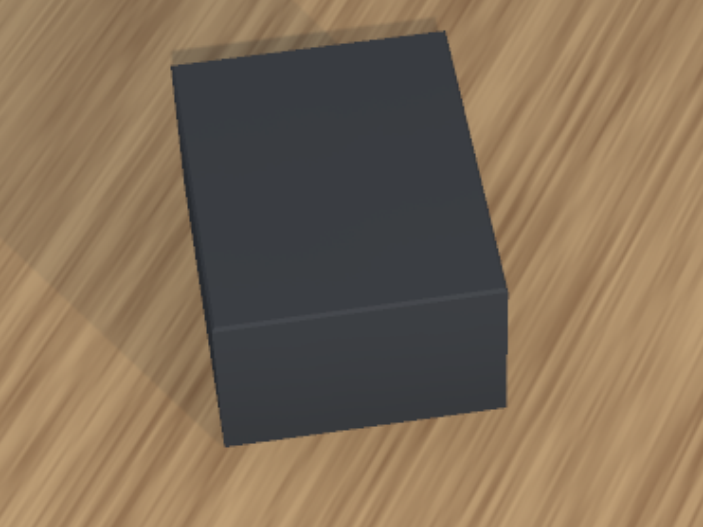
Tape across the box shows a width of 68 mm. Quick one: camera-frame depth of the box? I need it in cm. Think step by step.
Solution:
True span = 6.8 cm (as stated)
Edge pixels: (196, 257), (489, 215)
Apparent span = sqrt((489 - 196)**2 + (257 - 215)**2) = 296 px
Focal length ~ 2880 px
Distance from the camera = focal length * true span / apparent span = 2880 * 6.8 / 296 = 66.2 cm
